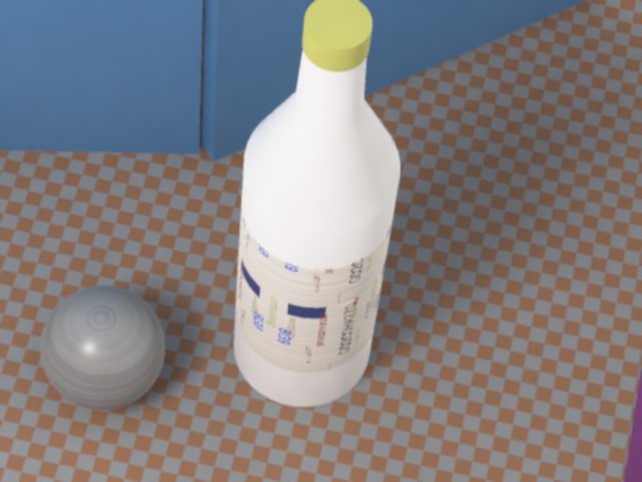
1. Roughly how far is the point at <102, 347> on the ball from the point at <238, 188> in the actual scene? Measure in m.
0.169 m
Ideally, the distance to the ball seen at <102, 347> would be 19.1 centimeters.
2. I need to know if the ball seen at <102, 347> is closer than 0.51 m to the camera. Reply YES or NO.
NO
